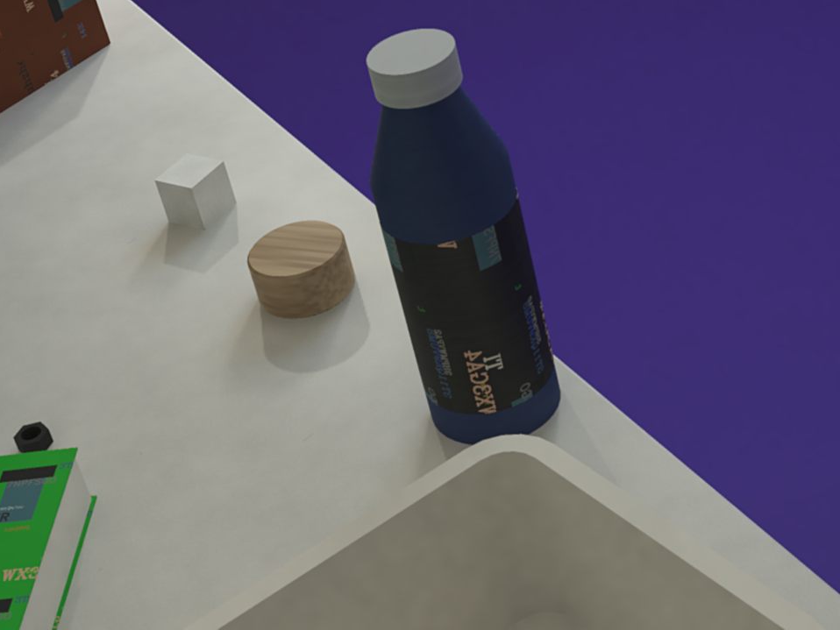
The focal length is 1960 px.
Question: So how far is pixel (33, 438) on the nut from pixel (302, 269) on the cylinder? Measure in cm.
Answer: ~12.8 cm

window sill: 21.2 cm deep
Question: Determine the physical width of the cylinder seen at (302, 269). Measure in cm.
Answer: ~4.1 cm

